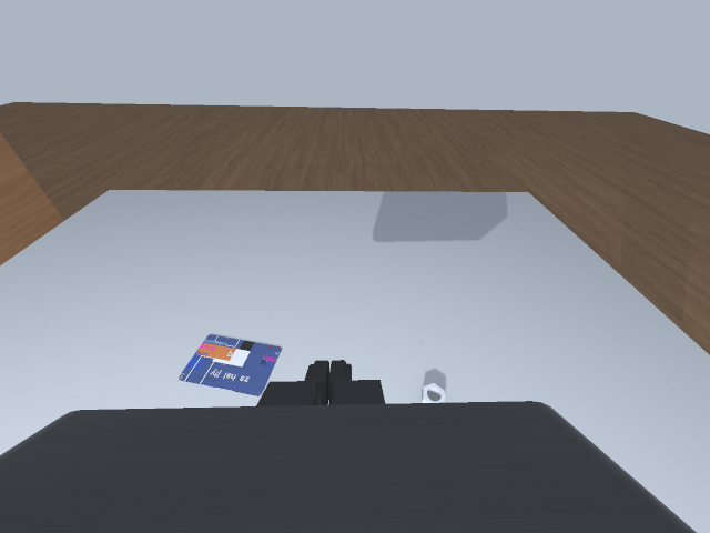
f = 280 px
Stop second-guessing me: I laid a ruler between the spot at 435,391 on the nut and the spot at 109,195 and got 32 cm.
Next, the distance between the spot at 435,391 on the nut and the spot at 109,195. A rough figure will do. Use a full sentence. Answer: Measured point to point, the spot at 435,391 on the nut and the spot at 109,195 are 32 cm apart.
